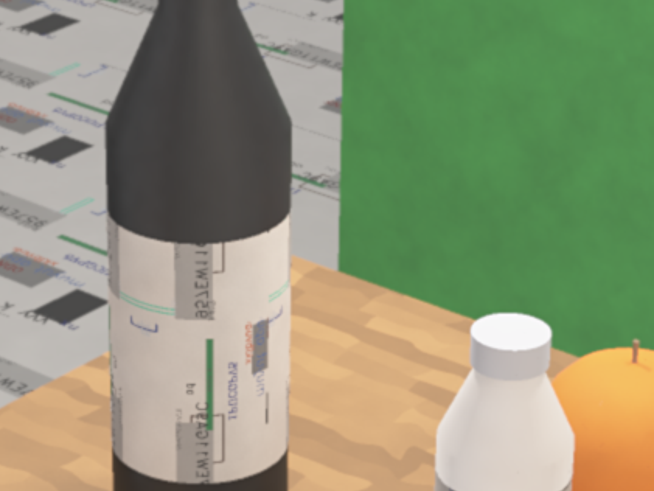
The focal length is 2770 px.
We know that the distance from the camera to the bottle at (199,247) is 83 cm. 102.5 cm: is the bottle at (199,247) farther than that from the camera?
no

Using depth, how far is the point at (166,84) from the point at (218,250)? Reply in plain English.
5.3 cm

